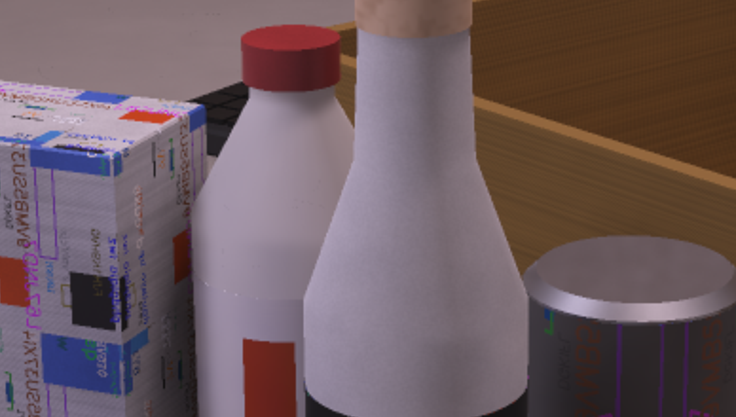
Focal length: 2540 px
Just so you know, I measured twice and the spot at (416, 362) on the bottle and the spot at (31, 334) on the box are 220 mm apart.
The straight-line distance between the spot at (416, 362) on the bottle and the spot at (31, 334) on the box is 220 mm.
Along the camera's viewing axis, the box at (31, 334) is 969 mm out.
